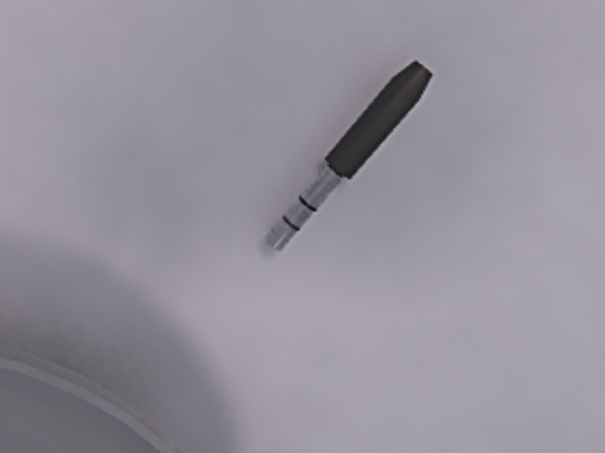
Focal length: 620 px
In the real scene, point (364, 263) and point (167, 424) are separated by 8.9 centimeters, point to point.
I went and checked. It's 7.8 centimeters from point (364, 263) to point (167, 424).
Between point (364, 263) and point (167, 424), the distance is 7.8 centimeters.
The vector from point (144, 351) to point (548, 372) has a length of 11.9 centimeters.
